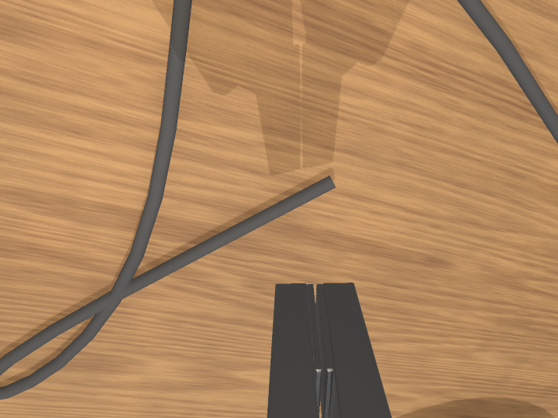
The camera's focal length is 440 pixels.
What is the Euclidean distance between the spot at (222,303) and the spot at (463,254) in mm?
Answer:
113 mm.
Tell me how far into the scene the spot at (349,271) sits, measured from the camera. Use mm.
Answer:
195 mm.
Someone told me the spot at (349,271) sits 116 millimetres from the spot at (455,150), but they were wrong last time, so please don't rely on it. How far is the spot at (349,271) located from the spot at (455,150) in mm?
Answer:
68 mm.
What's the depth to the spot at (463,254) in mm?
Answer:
204 mm.
